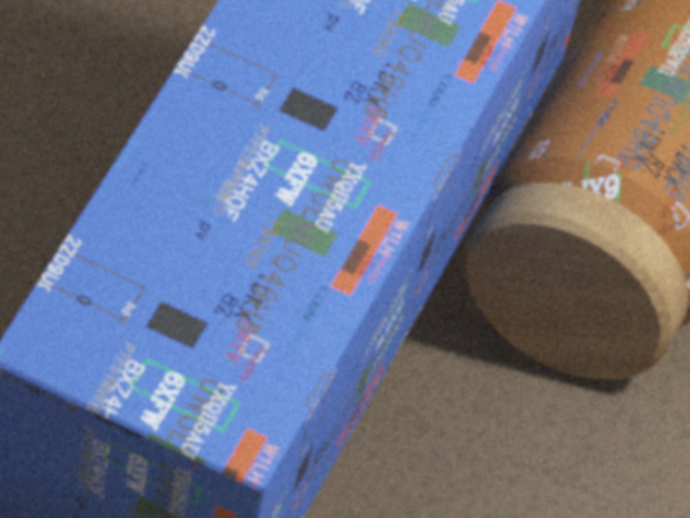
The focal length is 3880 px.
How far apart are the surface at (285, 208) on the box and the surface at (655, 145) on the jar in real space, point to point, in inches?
4.8 inches
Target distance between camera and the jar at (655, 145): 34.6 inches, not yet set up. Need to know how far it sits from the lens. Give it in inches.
38 inches
